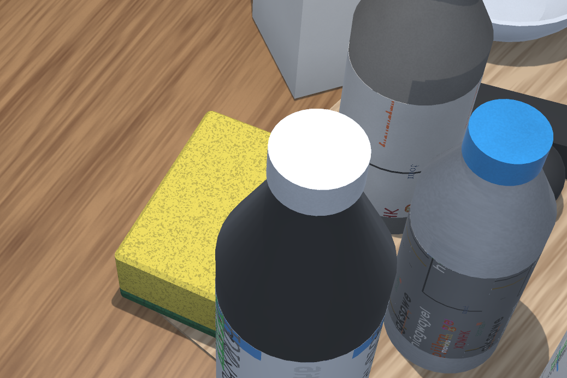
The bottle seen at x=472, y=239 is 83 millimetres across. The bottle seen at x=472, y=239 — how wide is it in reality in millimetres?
Using the given value, 83 millimetres.
